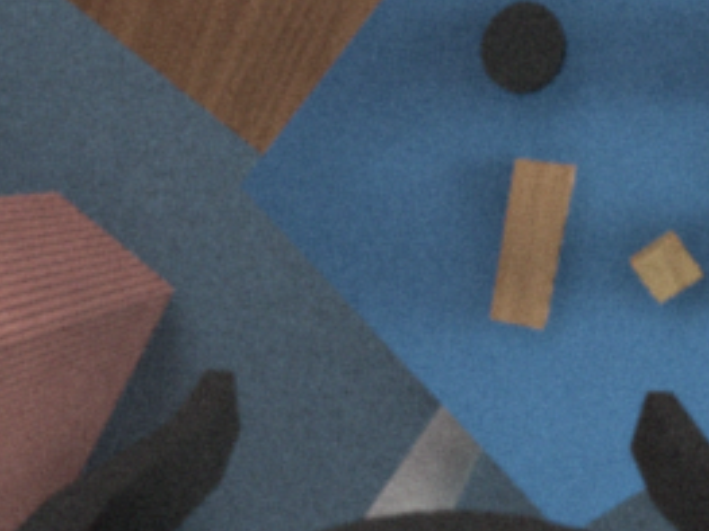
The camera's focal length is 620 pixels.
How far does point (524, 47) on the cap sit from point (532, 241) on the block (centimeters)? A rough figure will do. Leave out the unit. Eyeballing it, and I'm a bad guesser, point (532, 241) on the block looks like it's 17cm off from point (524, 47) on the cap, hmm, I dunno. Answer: 12
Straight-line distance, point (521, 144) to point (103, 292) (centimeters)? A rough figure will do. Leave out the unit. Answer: 99
